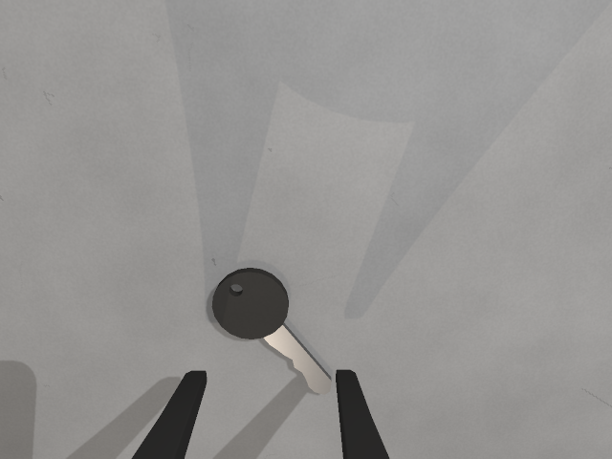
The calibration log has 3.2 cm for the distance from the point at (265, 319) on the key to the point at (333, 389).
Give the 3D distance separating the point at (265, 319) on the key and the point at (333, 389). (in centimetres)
3.2cm.
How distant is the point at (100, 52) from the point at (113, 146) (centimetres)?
Roughly 2.1cm.
